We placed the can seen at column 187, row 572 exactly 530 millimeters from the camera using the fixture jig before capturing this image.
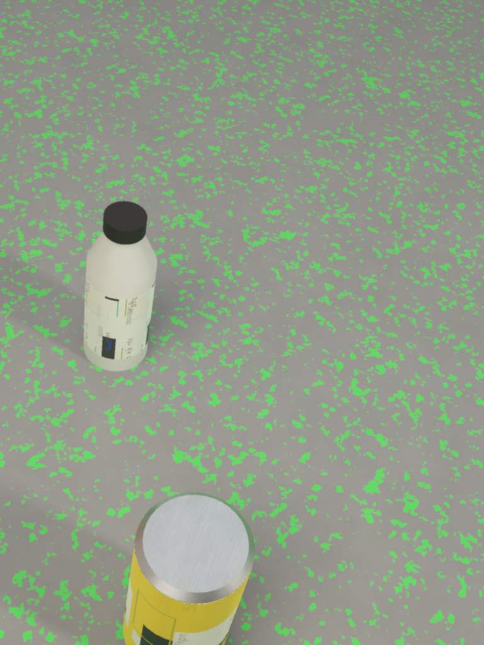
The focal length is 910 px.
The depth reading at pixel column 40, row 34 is 1093 millimeters.
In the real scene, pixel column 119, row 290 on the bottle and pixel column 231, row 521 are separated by 228 millimeters, point to point.
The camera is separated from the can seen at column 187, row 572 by 530 millimeters.
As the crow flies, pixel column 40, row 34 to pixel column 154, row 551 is 761 millimeters.
